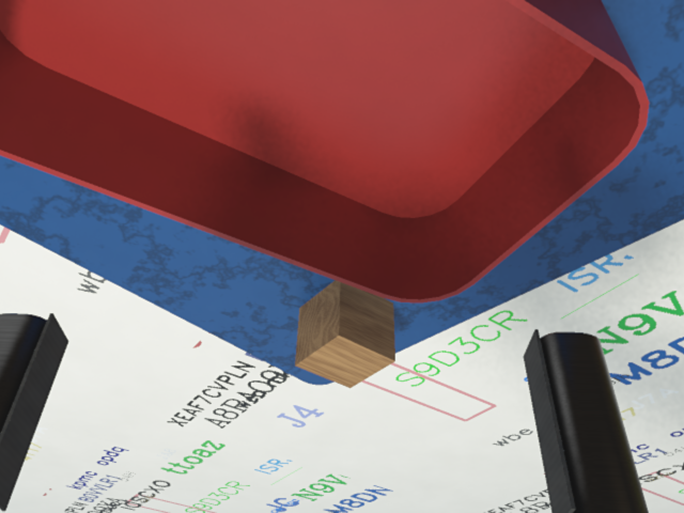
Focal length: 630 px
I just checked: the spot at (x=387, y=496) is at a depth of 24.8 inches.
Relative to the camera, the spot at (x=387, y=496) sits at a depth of 24.8 inches.
